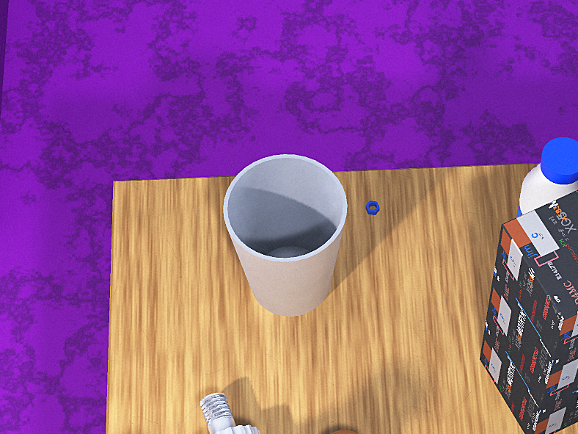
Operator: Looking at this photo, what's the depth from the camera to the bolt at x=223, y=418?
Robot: about 1141 mm
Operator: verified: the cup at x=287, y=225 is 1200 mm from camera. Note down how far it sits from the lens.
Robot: 1200 mm
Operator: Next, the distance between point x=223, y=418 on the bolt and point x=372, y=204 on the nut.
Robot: about 219 mm
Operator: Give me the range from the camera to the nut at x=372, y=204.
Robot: about 1238 mm
